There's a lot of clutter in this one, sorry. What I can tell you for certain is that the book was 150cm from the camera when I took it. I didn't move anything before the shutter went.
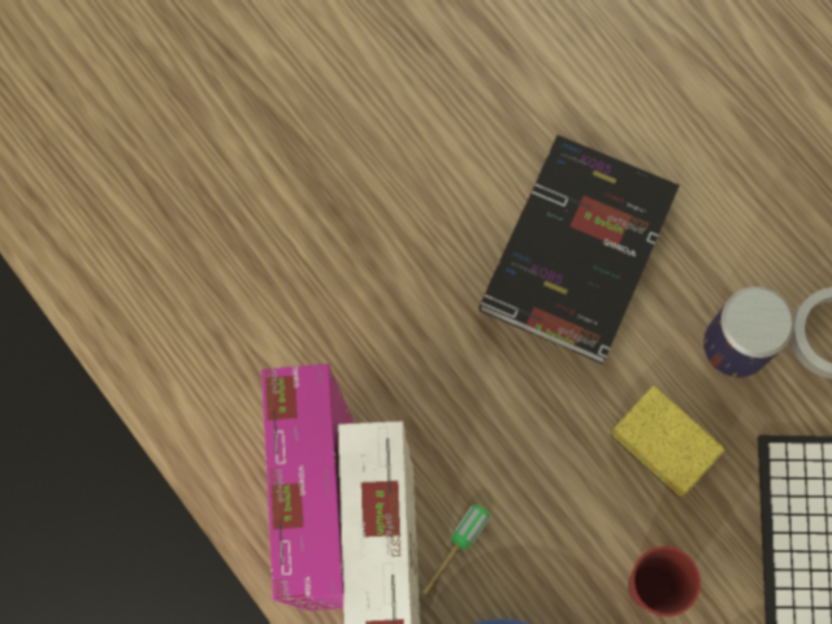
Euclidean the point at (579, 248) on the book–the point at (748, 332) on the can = 22cm
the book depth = 150cm
